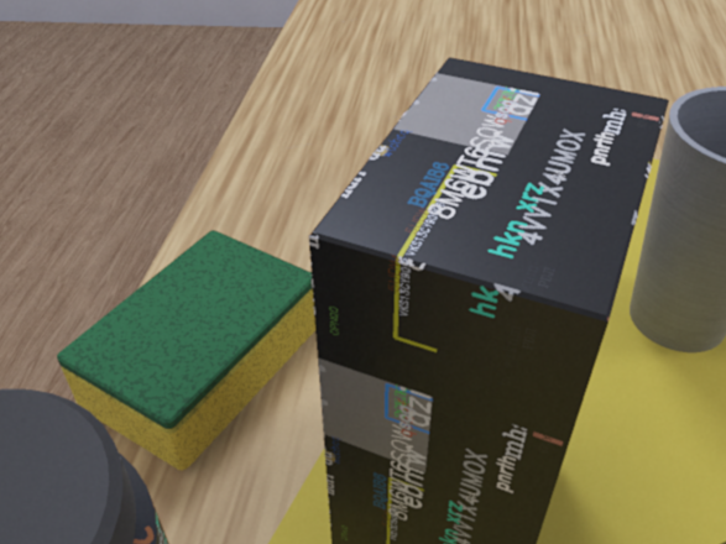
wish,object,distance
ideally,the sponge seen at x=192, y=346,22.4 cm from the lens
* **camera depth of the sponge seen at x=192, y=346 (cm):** 30.6
